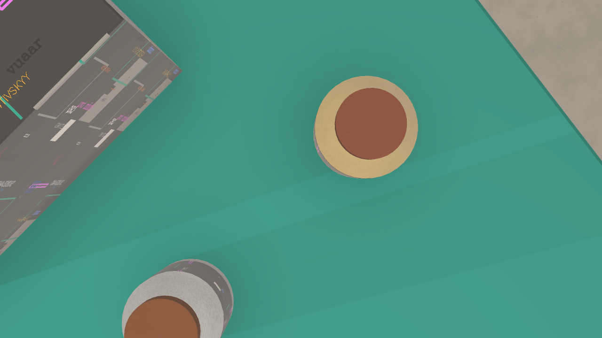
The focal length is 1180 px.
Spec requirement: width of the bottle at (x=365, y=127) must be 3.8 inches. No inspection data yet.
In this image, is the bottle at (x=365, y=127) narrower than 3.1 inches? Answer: yes
